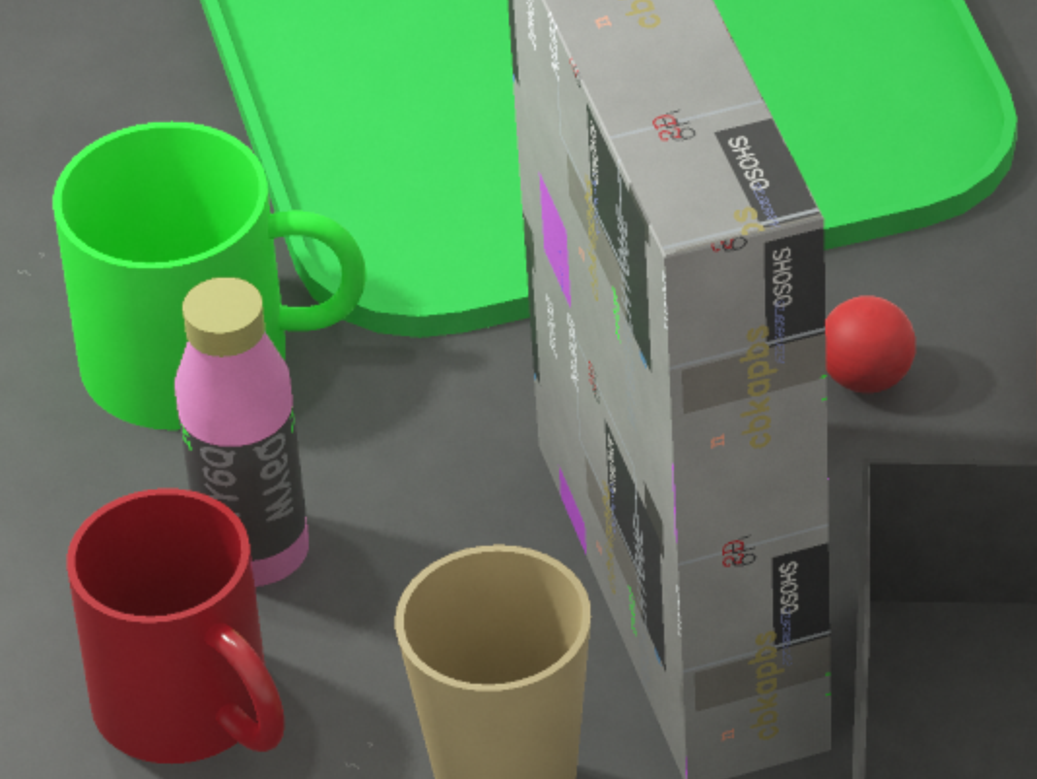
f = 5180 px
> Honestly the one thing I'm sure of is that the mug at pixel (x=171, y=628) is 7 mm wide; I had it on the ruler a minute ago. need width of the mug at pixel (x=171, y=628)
7 mm can't be right. It looks like about 7 cm.
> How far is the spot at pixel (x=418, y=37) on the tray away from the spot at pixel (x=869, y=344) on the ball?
Approx. 30 cm
